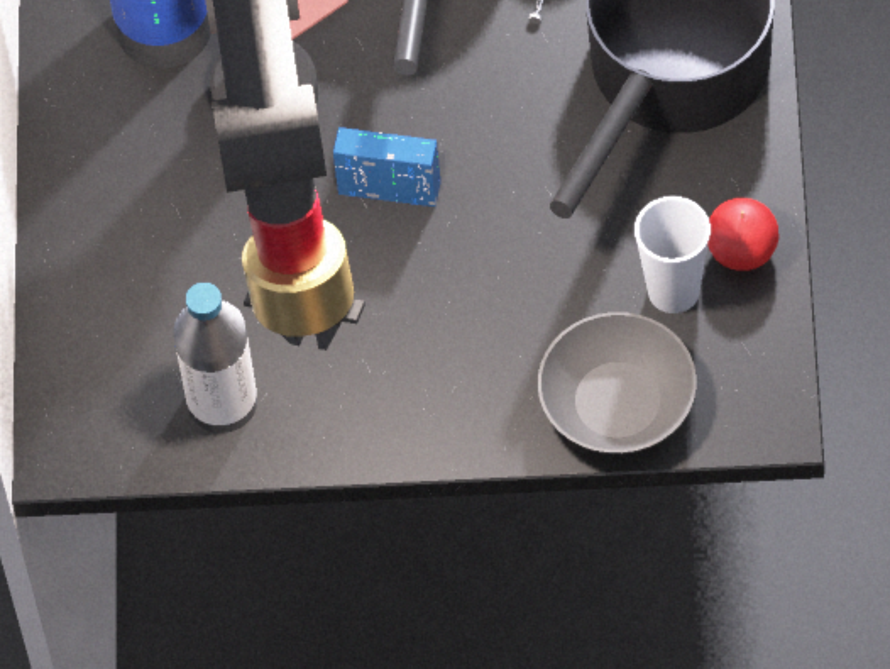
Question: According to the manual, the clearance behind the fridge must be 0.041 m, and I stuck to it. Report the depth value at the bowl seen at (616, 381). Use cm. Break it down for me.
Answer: Actual span ≈ 13.7 cm
Edges: (538, 381), (694, 381)
Span in pixels = 694 - 538 = 156 px
Focal length ≈ 5280 px
Distance = focal length * actual span / span in pixels = 5280 * 13.7 / 156 = 463.7 cm
